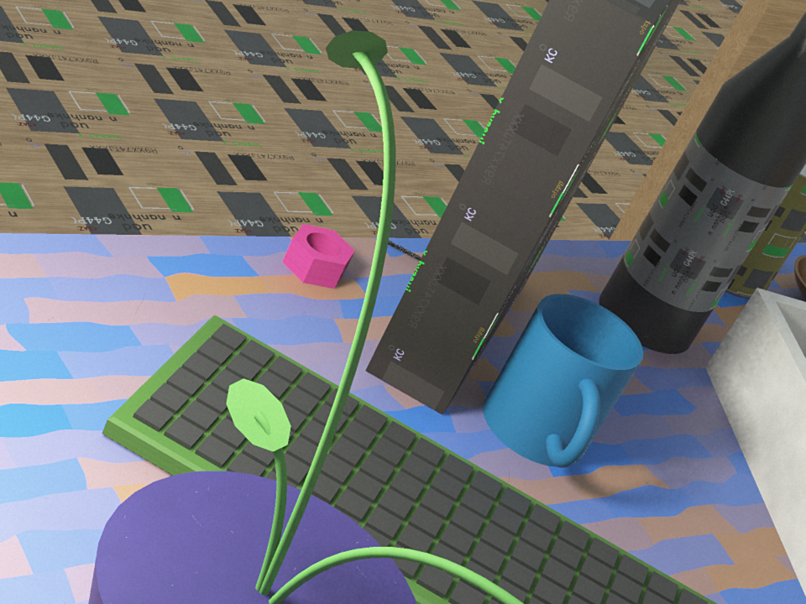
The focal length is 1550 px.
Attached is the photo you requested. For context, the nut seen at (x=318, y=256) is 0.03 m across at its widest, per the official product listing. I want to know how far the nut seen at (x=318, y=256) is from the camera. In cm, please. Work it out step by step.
Actual span ≈ 3.0 cm (from the question)
Edge pixels: (291, 243), (345, 269)
Span in pixels = √((345 − 291)² + (269 − 243)²) = 60 px
Depth = focal length × actual span / span in pixels = 1550 × 3.0 / 60 = 77.5 cm
